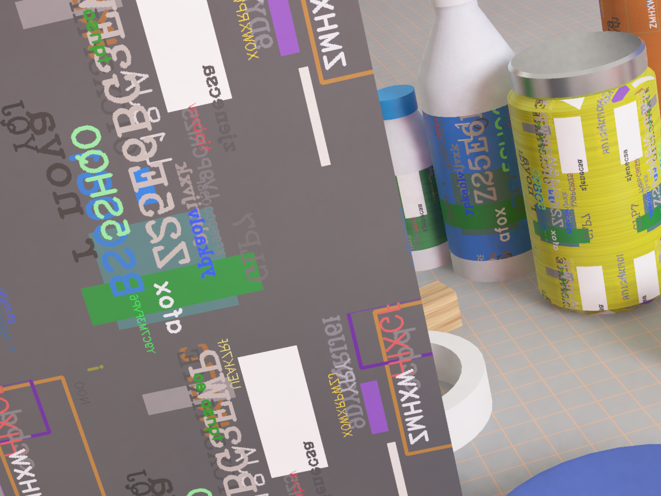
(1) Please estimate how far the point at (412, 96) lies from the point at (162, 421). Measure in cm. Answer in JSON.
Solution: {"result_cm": 34.3}
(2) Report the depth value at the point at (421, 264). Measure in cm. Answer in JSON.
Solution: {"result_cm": 80.8}
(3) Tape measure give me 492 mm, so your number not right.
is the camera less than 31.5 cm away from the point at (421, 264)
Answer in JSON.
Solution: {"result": false}
